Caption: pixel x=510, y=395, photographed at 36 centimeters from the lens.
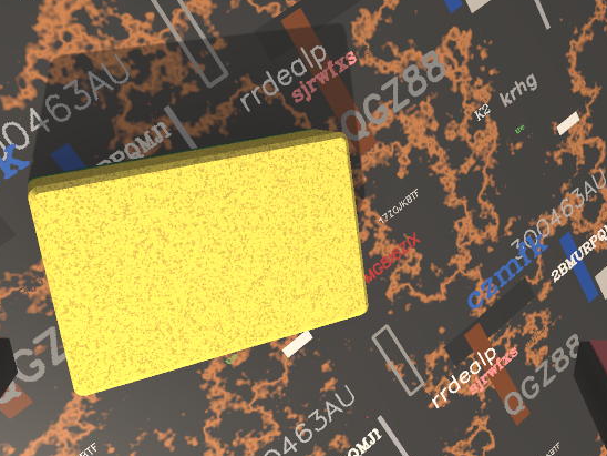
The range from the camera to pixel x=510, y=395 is 36 centimeters.
